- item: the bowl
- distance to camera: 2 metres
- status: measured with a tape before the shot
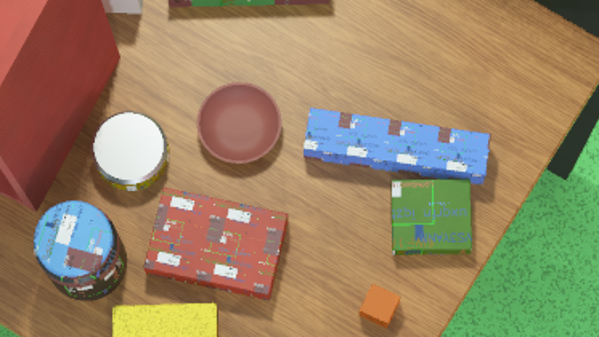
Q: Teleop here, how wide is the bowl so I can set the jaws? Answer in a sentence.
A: The width across the bowl works out to 0.1 metres.
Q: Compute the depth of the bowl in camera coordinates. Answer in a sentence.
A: The depth of the bowl is 2 metres.
